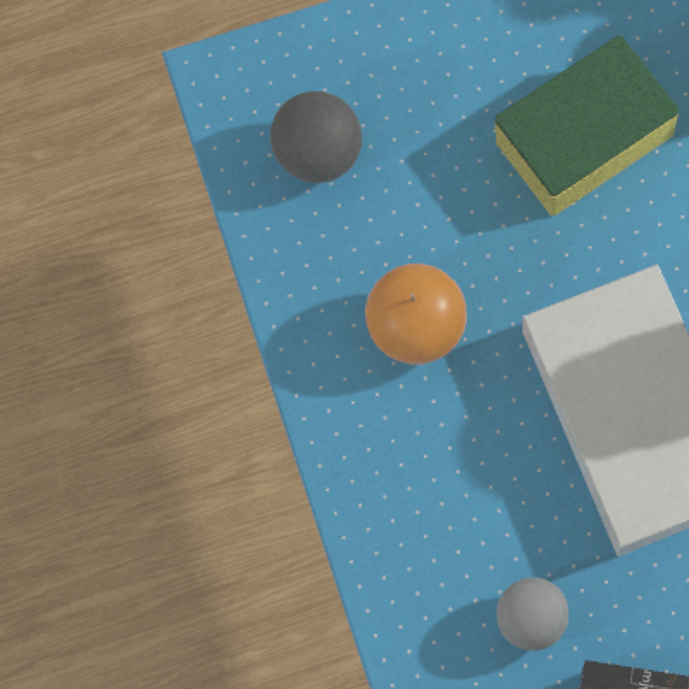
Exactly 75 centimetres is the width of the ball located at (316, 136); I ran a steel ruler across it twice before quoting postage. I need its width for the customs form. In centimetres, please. About 5.4 centimetres, going by the photo. Is 75 centimetres a typo?
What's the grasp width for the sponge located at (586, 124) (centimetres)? Approx. 7 centimetres
